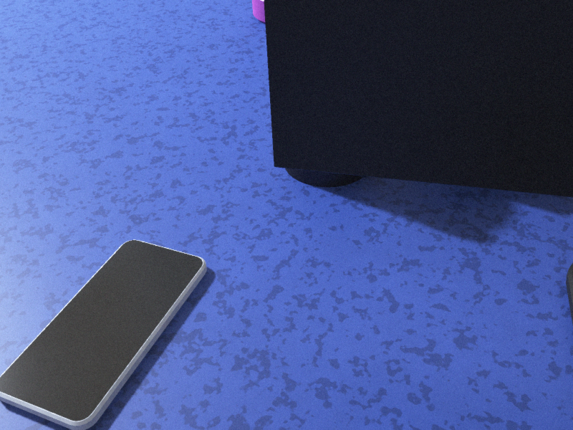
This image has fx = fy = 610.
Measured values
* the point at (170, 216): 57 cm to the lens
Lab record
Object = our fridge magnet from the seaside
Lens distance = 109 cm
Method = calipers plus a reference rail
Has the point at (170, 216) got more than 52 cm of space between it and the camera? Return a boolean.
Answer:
true
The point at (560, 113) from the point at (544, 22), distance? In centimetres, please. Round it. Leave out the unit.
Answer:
5
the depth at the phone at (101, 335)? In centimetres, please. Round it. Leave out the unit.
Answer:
45
